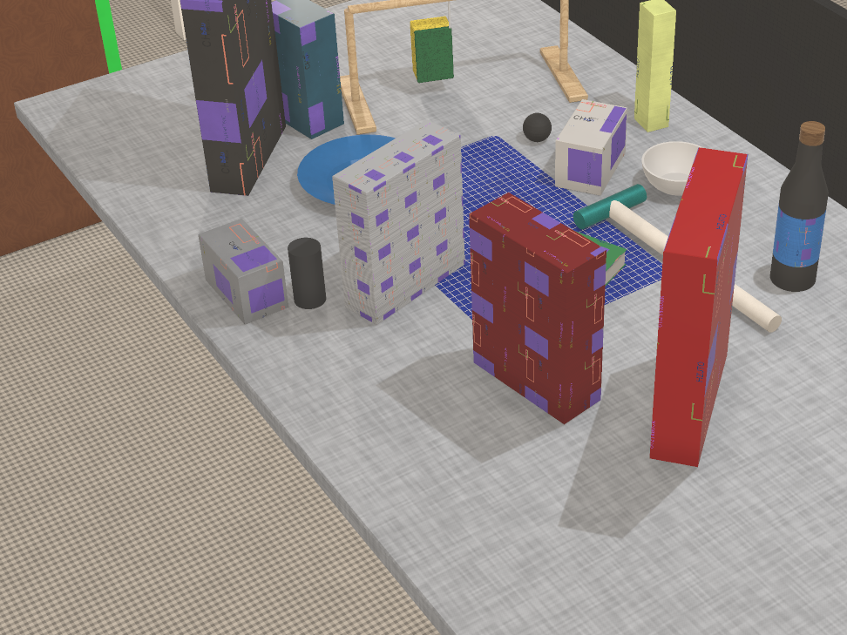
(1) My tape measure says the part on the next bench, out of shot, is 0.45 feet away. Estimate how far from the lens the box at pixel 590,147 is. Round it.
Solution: Approx. 7 feet
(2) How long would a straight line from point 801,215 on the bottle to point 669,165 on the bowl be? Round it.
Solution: Approx. 1 foot
